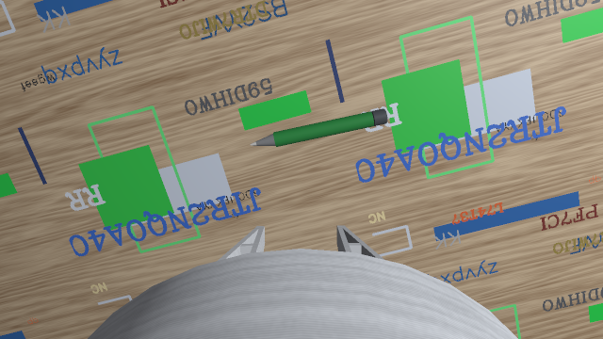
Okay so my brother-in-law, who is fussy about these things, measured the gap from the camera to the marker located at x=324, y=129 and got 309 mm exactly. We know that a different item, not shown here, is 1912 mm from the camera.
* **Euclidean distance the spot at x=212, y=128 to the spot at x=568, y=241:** 348 mm
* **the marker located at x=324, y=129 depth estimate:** 309 mm
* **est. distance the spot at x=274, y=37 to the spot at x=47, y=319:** 352 mm
